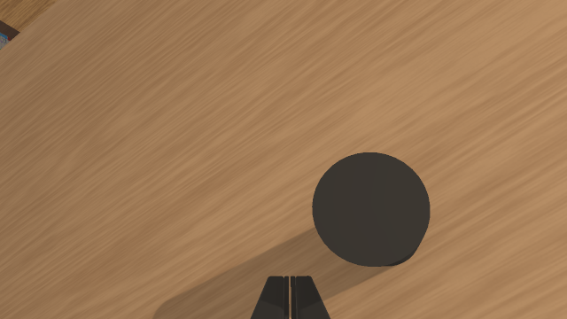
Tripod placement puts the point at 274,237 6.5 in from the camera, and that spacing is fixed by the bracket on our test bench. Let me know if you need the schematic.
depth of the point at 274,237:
6.5 in
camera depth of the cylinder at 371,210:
3.4 in
